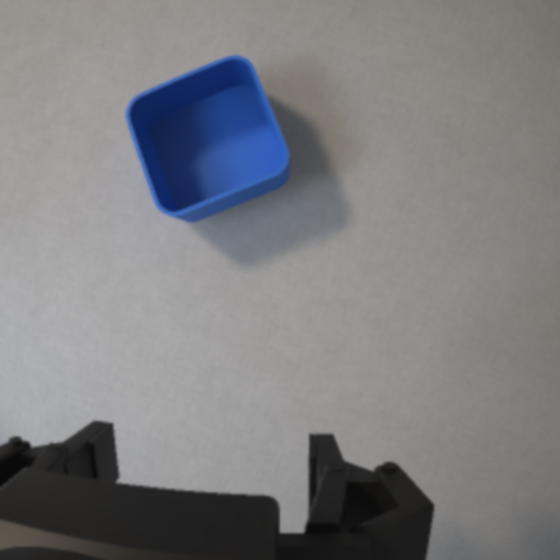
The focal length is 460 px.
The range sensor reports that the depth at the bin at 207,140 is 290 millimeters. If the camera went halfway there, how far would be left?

Going by the figure you gave, it's 145 millimeters.

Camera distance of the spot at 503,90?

That's 284 millimeters.

